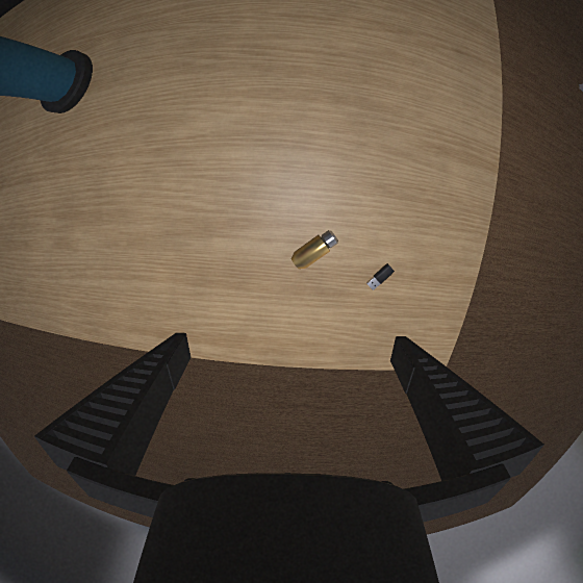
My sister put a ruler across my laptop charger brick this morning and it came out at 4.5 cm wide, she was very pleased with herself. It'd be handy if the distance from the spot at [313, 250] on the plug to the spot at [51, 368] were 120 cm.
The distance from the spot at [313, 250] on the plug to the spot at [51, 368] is 234 cm.
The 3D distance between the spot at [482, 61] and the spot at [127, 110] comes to 44 cm.
